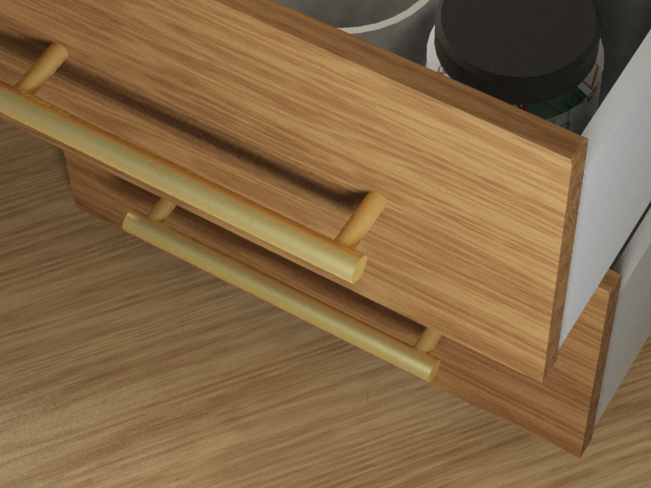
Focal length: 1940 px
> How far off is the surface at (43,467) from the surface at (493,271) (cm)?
31.3
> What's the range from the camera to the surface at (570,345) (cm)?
82.9
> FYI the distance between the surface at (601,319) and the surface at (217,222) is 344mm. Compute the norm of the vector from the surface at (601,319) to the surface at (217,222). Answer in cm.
34.4
